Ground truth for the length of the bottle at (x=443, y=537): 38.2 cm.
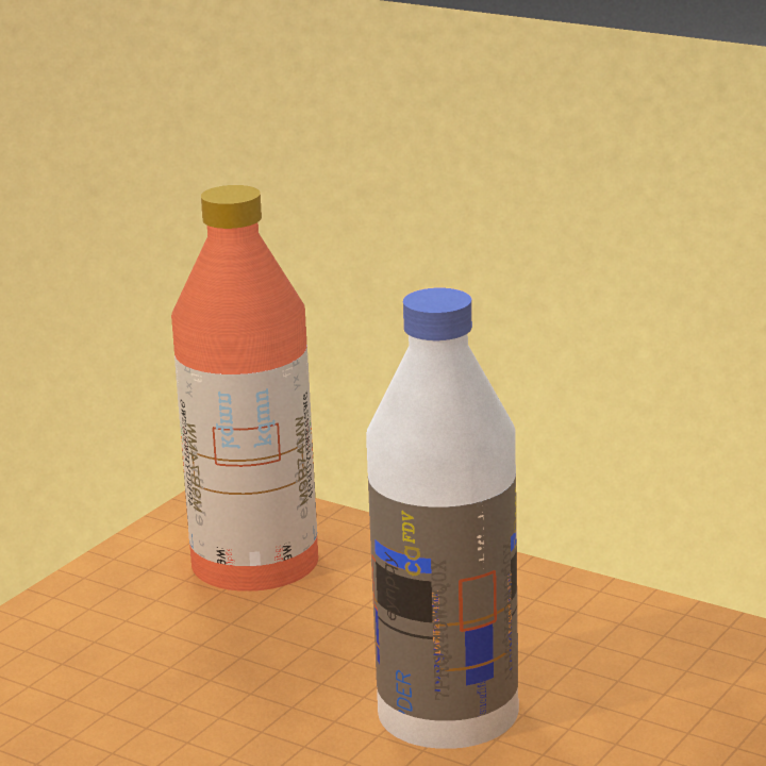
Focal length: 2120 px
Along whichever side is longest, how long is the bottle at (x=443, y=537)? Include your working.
Actual size = 38.2 cm, as given
So the length is 38.2 cm.
